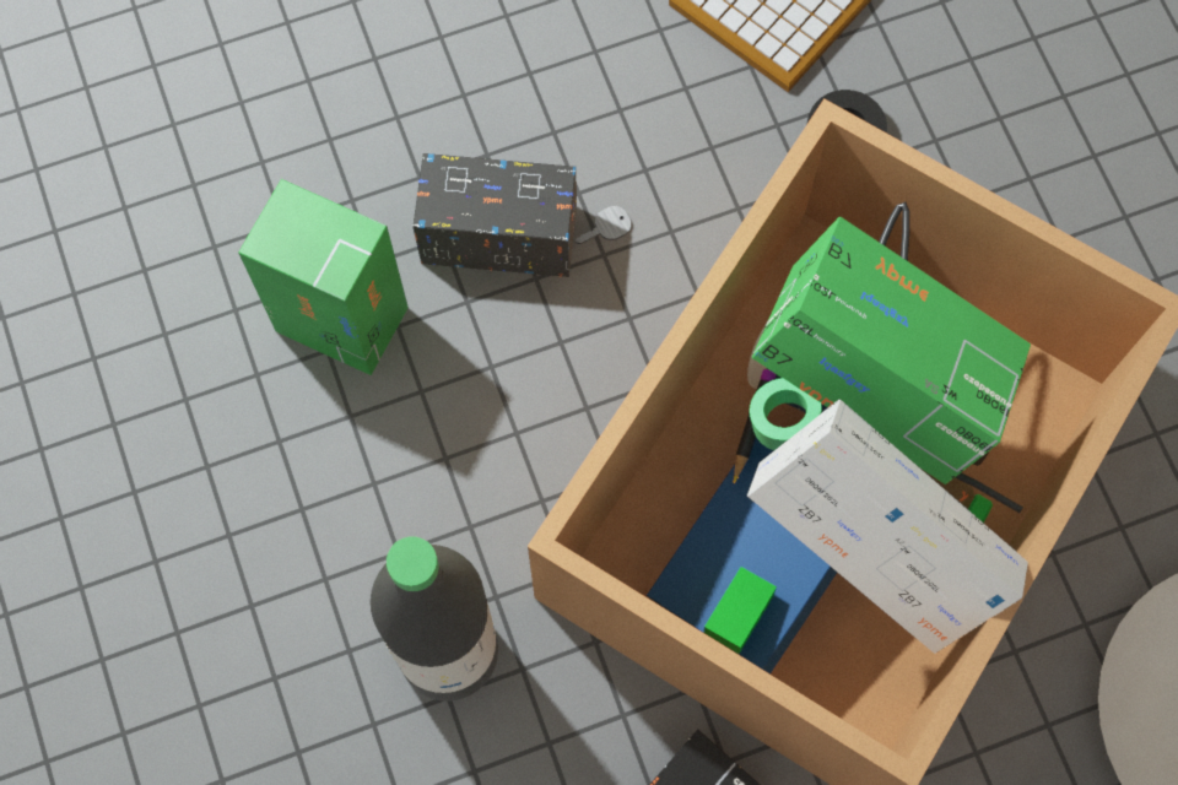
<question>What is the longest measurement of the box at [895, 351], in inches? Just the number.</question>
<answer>7</answer>
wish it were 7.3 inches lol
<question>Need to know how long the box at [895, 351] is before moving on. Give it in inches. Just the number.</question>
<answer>7</answer>
